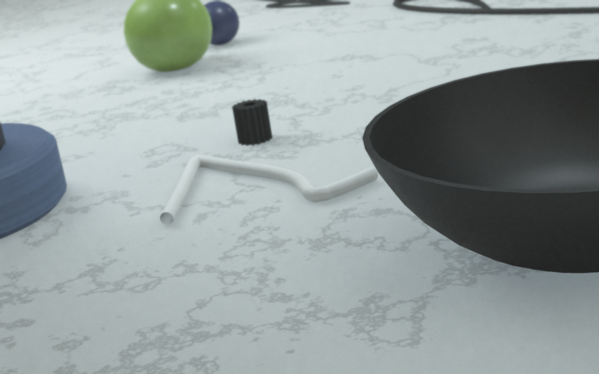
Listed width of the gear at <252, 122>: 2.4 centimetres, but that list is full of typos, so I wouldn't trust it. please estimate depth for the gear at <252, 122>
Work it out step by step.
Real span ≈ 2.1 cm
Opposite edges: (235, 125), (269, 119)
Span in pixels = sqrt((269 - 235)^2 + (125 - 119)^2) = 35 px
Focal length ≈ 1000 px
Distance = focal length * real span / span in pixels = 1000 * 2.1 / 35 = 60.0 cm
